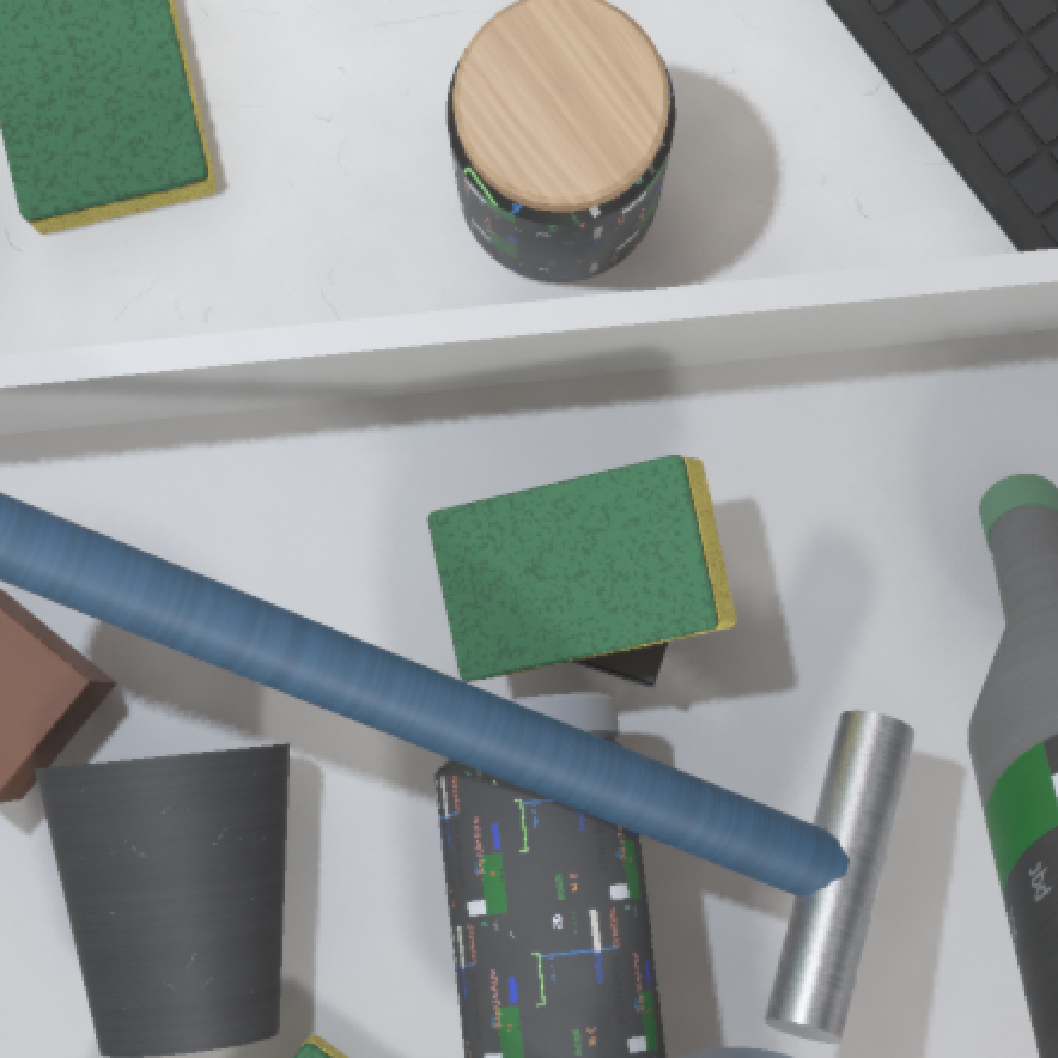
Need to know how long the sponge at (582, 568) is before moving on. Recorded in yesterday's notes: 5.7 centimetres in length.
5.7 centimetres.
